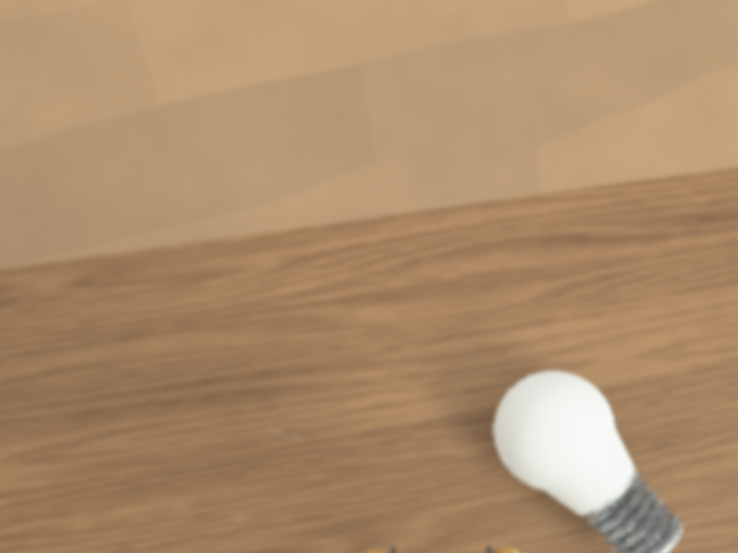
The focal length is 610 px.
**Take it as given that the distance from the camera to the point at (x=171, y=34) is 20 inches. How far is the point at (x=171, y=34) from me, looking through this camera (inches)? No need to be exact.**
20

